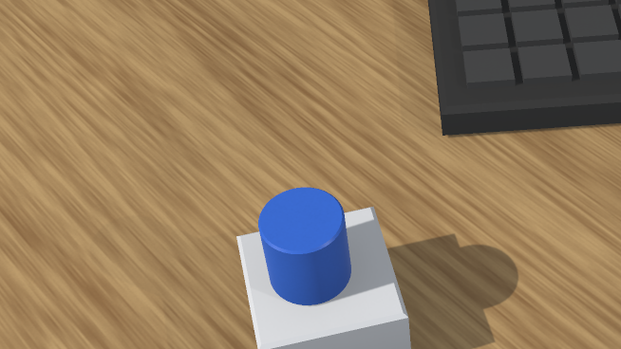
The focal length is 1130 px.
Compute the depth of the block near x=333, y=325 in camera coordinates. approx. 30.9cm
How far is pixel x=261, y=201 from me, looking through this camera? approx. 37.7cm
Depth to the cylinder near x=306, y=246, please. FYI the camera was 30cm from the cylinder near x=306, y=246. 30cm
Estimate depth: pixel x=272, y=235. approx. 30.4cm
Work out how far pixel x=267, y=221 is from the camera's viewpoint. approx. 30.7cm
